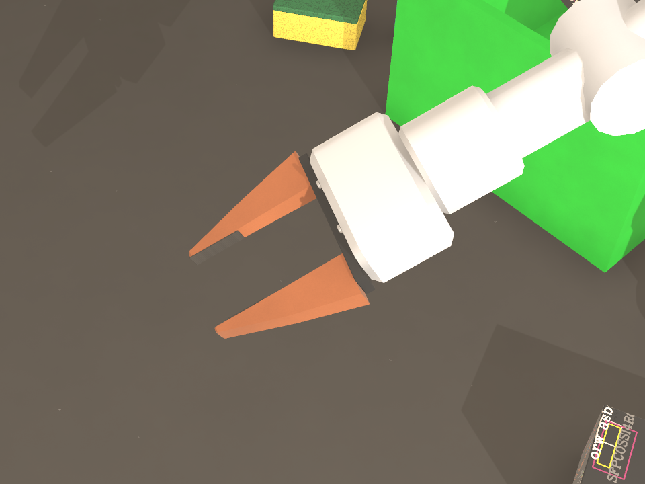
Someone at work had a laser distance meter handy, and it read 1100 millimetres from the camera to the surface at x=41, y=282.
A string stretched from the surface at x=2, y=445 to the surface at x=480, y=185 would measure 539 millimetres.
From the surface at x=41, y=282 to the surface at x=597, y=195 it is 611 millimetres.
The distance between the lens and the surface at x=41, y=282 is 1100 millimetres.
